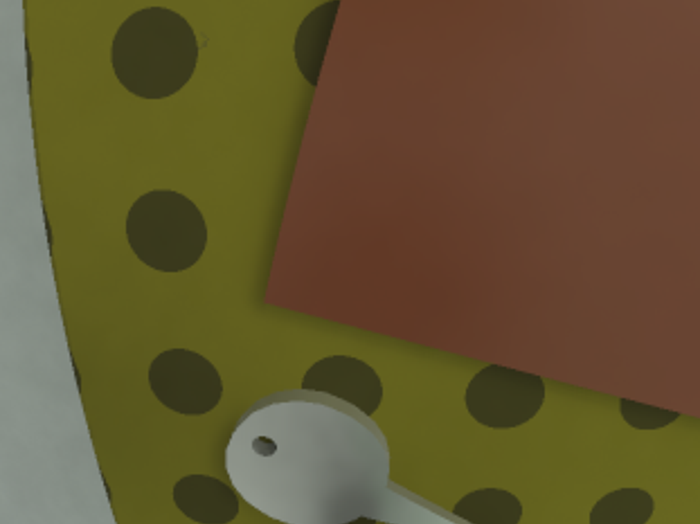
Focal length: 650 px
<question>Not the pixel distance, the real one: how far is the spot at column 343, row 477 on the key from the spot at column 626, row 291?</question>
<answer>about 53 millimeters</answer>
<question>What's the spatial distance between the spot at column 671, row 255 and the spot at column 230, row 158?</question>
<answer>about 62 millimeters</answer>
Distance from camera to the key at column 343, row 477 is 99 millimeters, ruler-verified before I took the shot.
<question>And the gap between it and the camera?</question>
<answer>99 millimeters</answer>
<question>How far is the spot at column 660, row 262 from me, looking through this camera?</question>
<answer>about 82 millimeters</answer>
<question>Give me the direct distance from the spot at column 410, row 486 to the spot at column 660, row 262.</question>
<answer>about 54 millimeters</answer>
